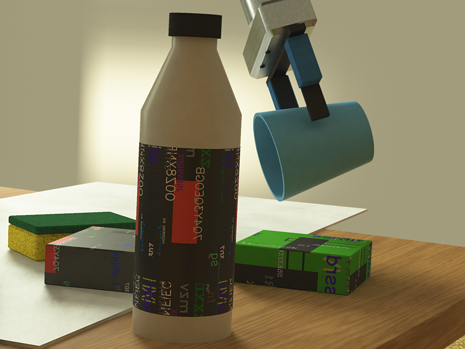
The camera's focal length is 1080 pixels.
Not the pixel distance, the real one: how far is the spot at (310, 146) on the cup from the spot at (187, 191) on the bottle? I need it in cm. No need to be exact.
I'd say 33 cm.
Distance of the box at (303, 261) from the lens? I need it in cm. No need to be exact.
About 75 cm.
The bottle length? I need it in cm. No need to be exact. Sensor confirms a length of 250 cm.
It looks closer to 18 cm, so I'd double-check that 250 cm.
